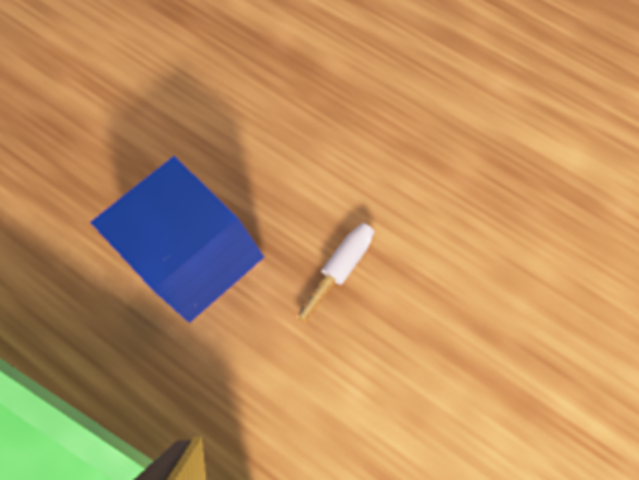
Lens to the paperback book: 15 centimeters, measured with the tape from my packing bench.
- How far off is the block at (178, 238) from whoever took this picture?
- ~27 centimeters.
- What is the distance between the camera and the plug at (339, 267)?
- ~28.3 centimeters.
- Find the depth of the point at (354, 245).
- ~28.5 centimeters.
